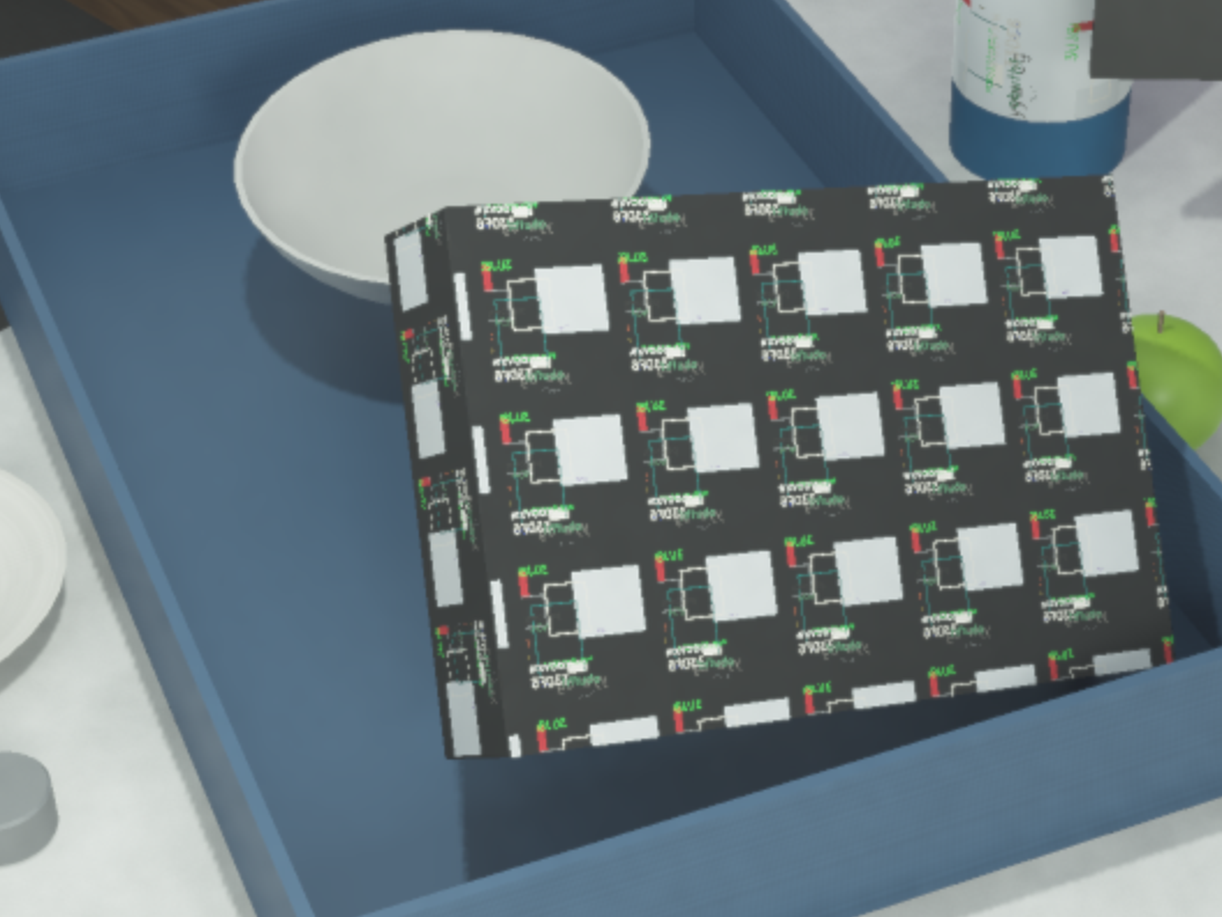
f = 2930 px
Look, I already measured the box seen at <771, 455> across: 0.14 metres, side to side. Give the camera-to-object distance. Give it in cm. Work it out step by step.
Real span = 14.0 cm (as stated)
Edges: (749, 192), (811, 714)
Span in pixels = √((811 − 749)² + (714 − 192)²) = 526 px
Depth = focal length × real span ÷ span in pixels = 2930 × 14.0 ÷ 526 = 78.0 cm
